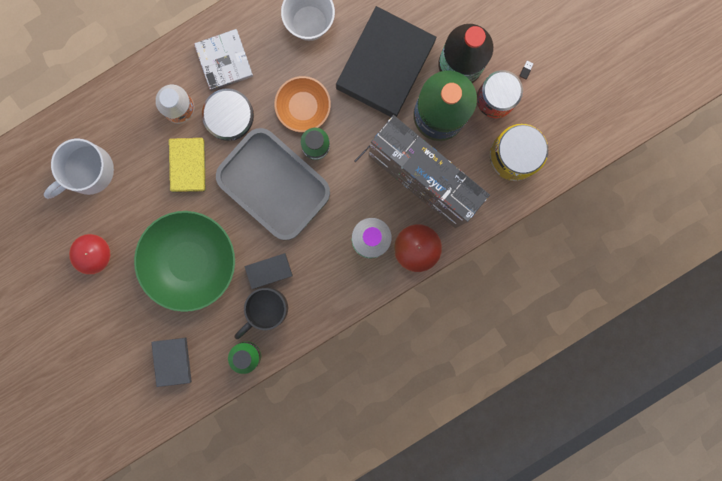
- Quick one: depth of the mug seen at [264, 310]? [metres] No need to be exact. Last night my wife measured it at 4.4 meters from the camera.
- The depth is 4.4 meters.
